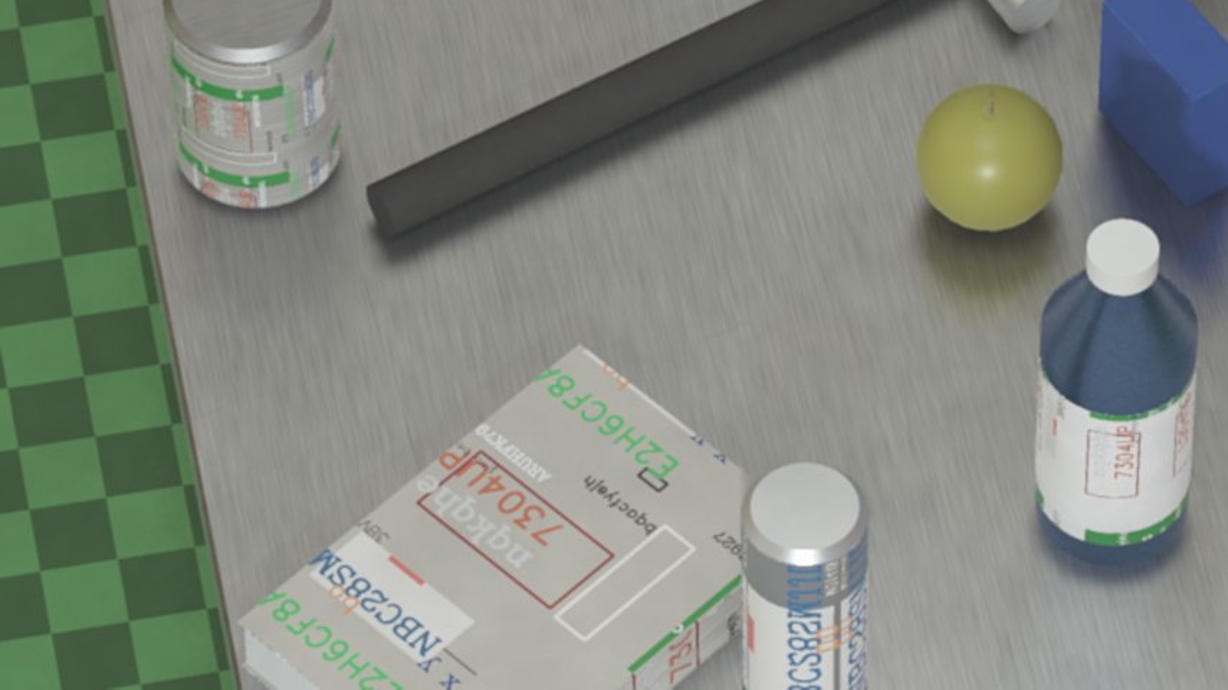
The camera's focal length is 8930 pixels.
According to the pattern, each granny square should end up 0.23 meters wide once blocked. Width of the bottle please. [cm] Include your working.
Distance from the camera ≈ 376.6 cm
Opposite edges: (1039, 389), (1194, 396)
Size in the image = √((1194 - 1039)² + (396 - 389)²) = 155 px
Physical size = distance from the camera × size in the image / focal length = 376.6 × 155 / 8930 = 6.5 cm
